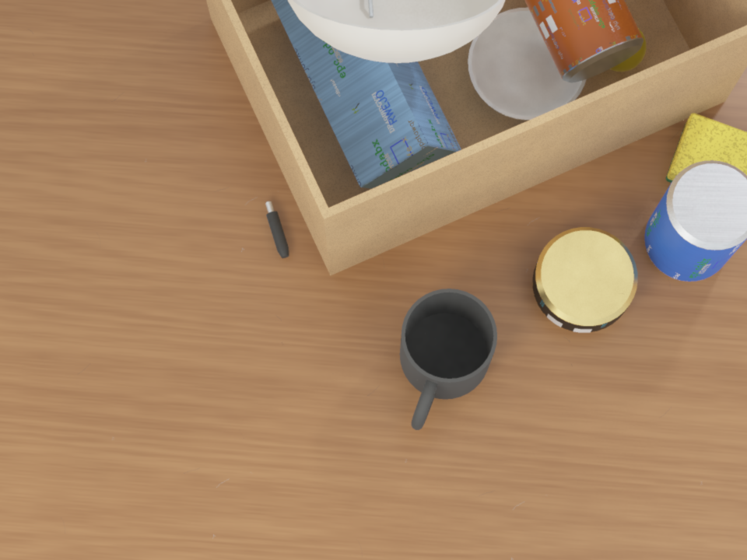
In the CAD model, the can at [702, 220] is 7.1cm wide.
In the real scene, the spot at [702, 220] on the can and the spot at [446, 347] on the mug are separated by 23.8cm, point to point.
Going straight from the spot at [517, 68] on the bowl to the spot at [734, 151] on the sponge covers 20cm.
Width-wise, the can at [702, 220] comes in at 7.1cm.
